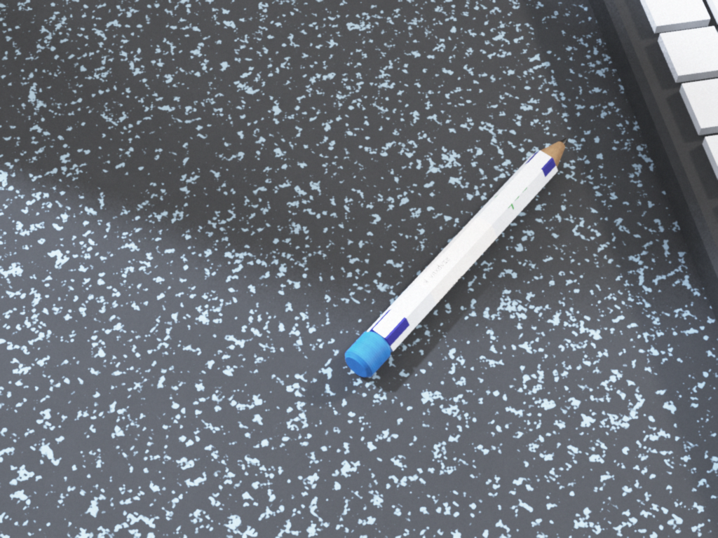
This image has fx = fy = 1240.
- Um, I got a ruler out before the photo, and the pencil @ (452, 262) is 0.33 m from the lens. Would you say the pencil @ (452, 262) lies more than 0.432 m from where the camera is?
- No
